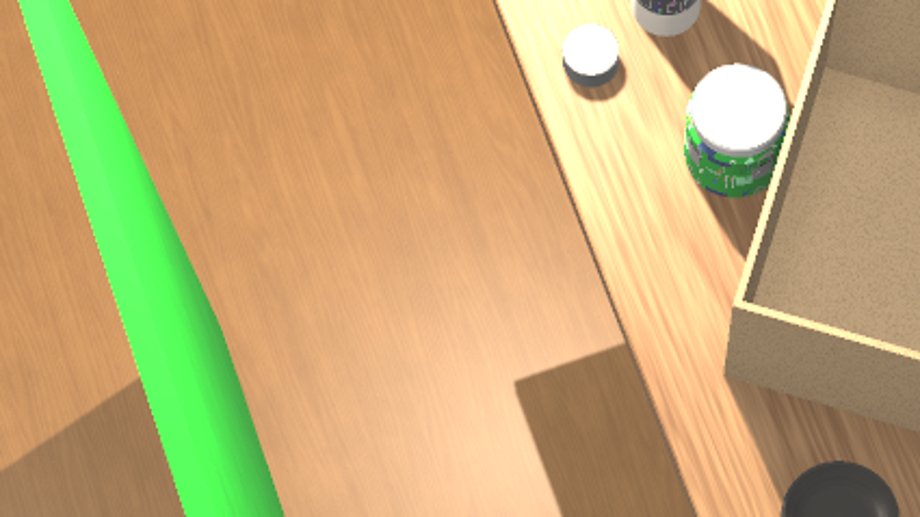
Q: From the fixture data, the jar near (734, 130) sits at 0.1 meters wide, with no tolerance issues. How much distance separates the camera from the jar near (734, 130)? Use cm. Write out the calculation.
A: True span = 10.0 cm (given)
Endpoints: (687, 115), (780, 144)
Span in pixels = √((780 − 687)² + (144 − 115)²) = 97 px
Focal length ≈ 2430 px
Depth = focal length × true span / span in pixels = 2430 × 10.0 / 97 = 250.5 cm
